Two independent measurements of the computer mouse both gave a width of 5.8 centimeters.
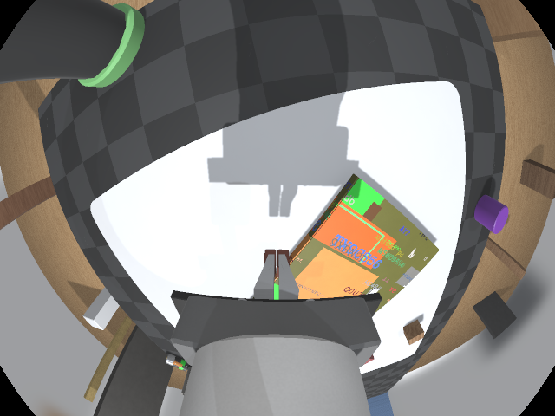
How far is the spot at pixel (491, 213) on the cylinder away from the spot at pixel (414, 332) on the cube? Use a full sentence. The spot at pixel (491, 213) on the cylinder and the spot at pixel (414, 332) on the cube are 23.1 centimeters apart.
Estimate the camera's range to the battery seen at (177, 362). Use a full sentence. The range from the camera to the battery seen at (177, 362) is 30.2 centimeters.
